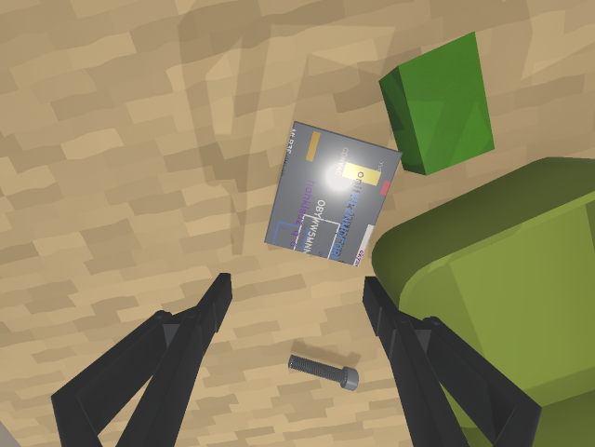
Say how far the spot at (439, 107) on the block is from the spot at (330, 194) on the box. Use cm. 6.6
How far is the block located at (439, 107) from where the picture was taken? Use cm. 12.1
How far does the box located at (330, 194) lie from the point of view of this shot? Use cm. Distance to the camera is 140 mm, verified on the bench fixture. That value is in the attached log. 14
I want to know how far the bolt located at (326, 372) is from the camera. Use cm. 20.3
